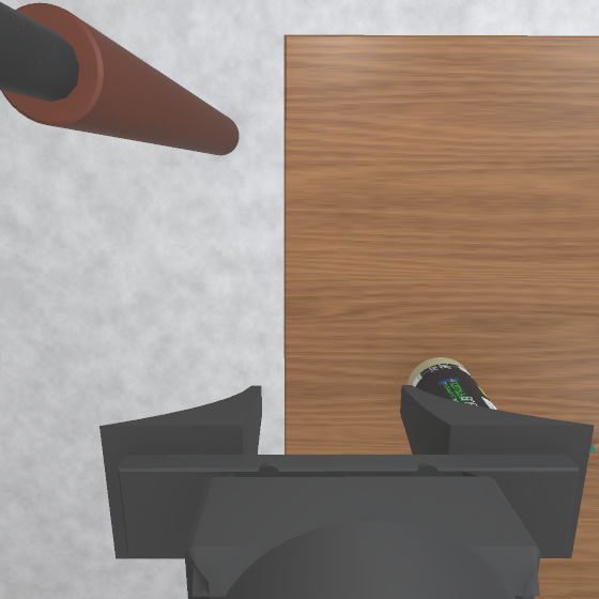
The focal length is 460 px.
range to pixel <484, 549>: 75mm
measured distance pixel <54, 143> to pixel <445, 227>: 1027mm
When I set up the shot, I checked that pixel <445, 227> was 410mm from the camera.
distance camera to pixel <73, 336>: 1208mm
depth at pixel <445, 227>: 410mm
